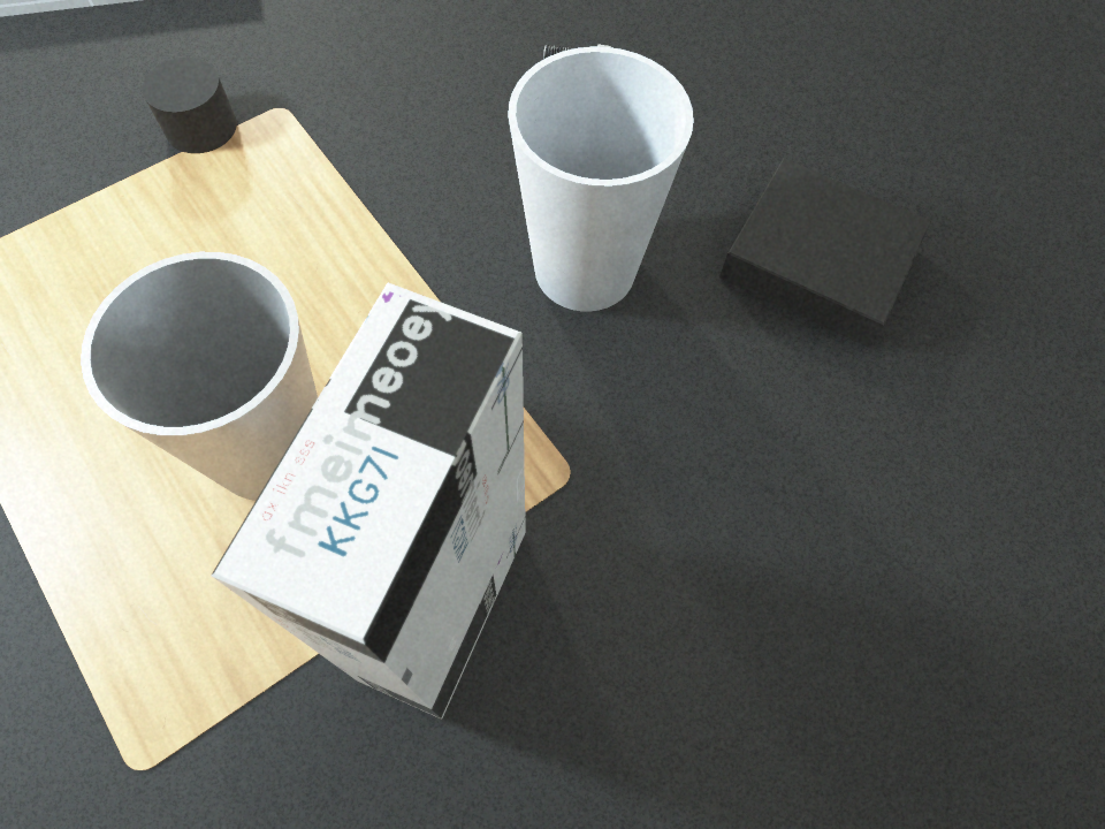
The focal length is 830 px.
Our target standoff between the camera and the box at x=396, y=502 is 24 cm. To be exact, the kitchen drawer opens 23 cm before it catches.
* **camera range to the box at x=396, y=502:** 18.7 cm
